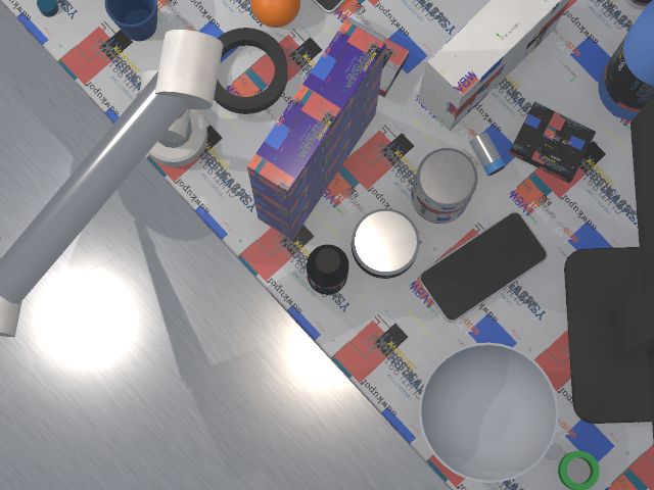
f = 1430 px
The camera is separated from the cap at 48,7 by 1.84 m.
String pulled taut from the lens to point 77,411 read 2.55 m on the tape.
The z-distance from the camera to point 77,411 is 2.55 m.
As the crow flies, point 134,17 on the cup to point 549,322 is 0.67 m.
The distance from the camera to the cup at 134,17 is 1.88 m.
